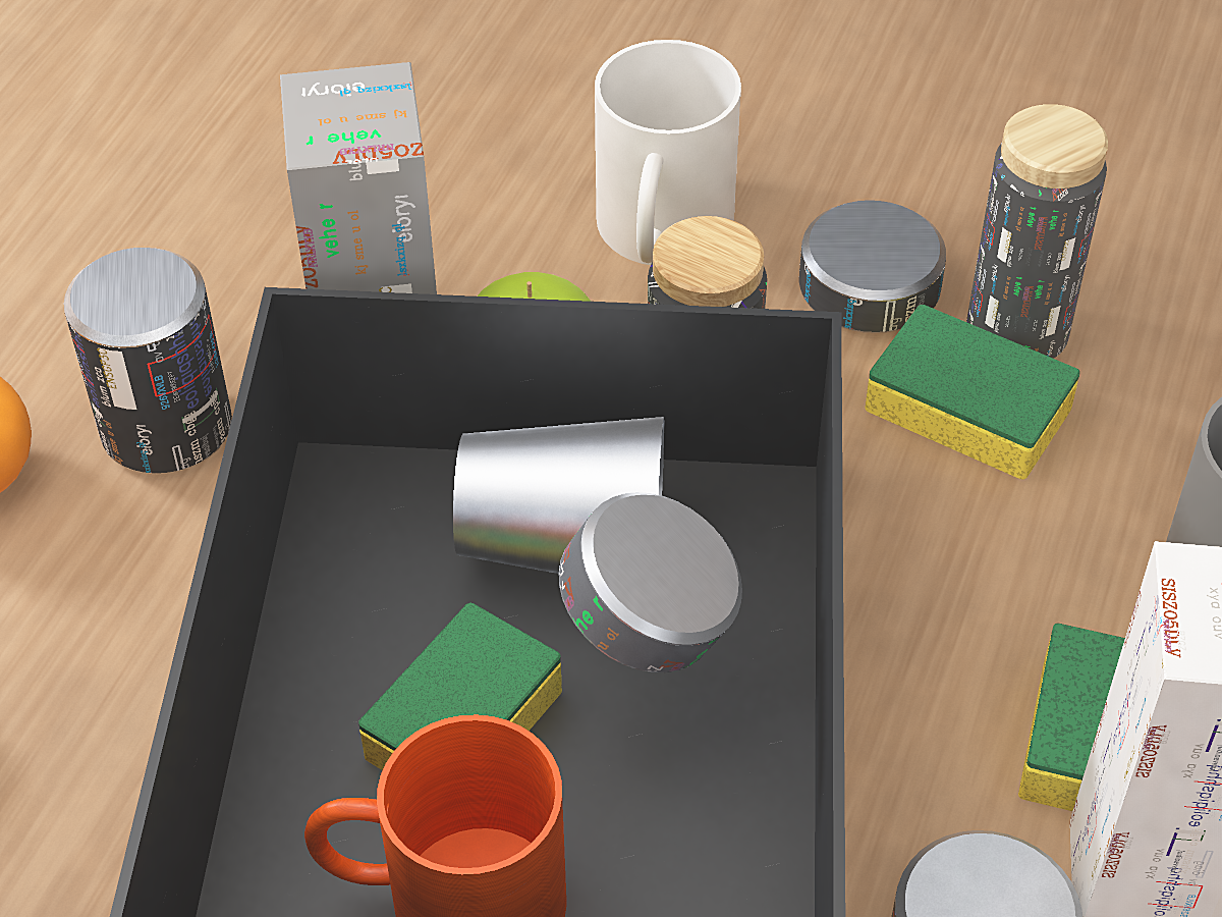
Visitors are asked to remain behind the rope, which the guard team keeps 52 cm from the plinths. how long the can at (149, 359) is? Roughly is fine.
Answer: 13 cm
